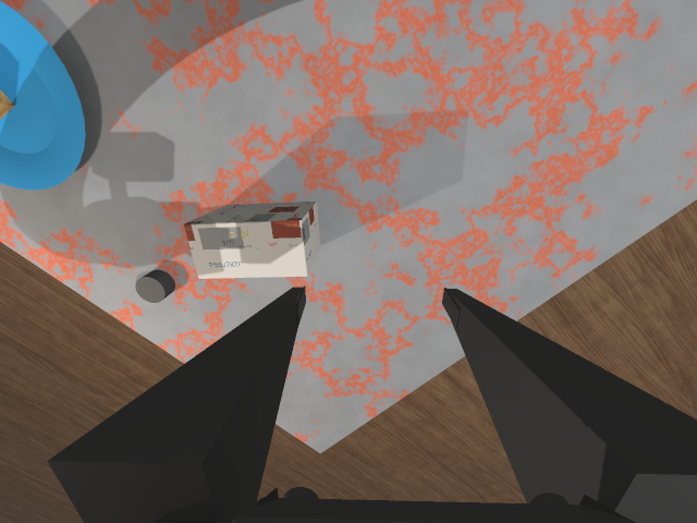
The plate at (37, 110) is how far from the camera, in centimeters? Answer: roughly 33.8 centimeters
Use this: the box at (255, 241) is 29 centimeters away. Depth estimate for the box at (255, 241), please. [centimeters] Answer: 29 centimeters
